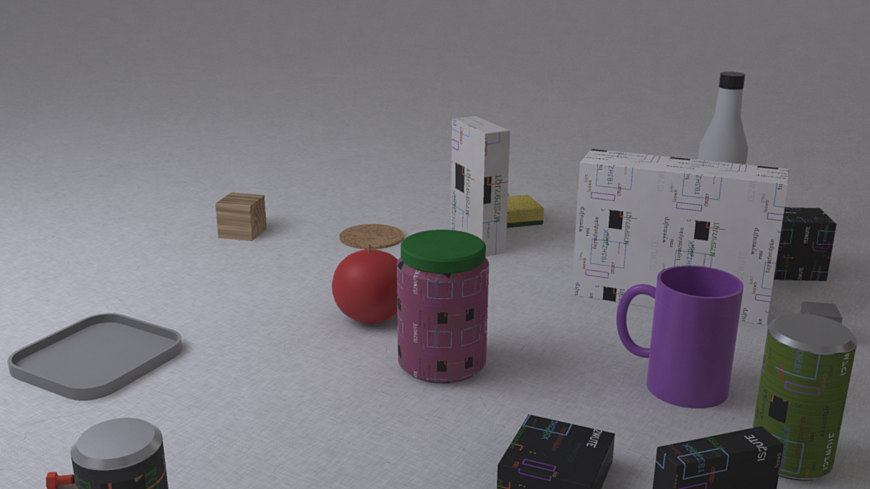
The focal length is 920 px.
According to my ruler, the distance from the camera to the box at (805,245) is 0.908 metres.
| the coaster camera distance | 1.022 metres |
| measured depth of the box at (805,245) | 0.908 metres |
